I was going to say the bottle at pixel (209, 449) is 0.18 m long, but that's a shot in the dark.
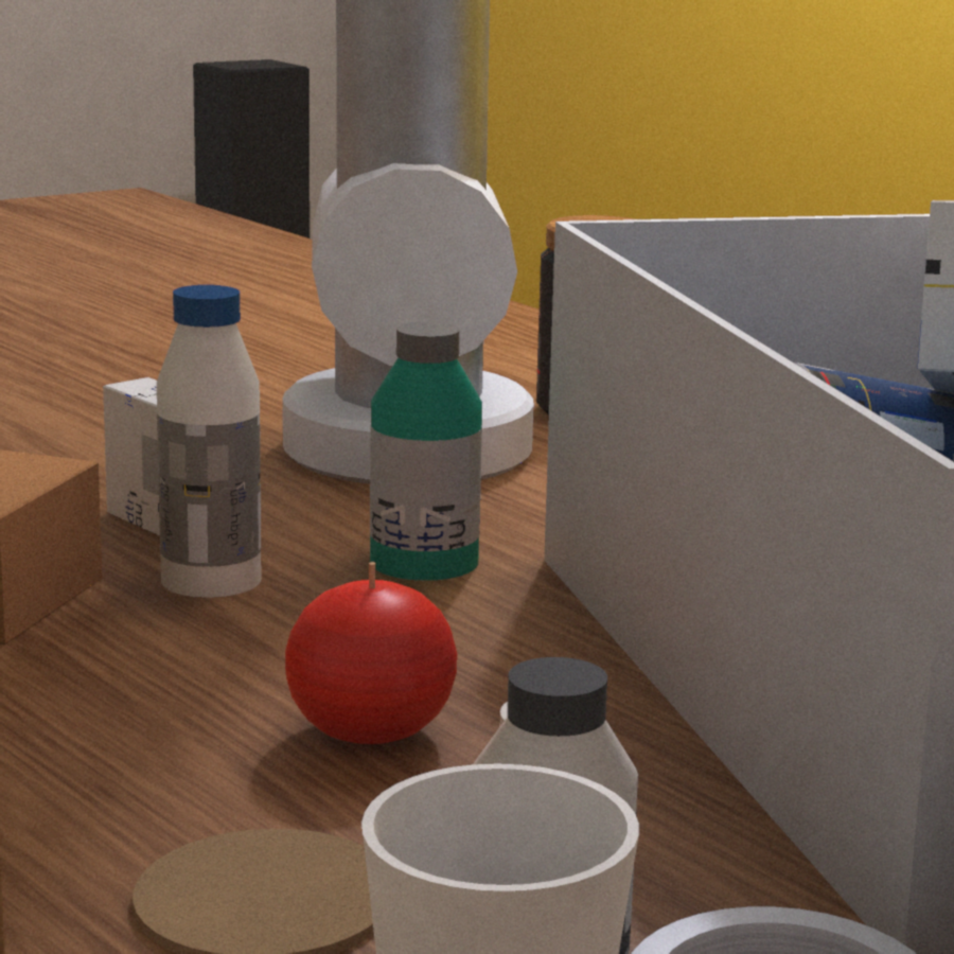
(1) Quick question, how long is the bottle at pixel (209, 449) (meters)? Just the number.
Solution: 0.144
